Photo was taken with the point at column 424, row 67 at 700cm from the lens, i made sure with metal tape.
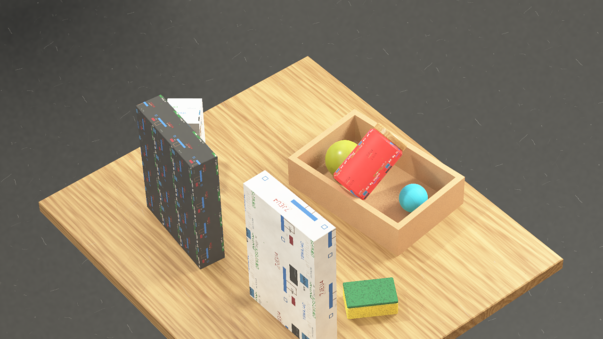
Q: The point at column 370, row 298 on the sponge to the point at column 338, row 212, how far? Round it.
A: 36cm.
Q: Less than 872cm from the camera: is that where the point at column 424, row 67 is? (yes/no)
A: Yes.
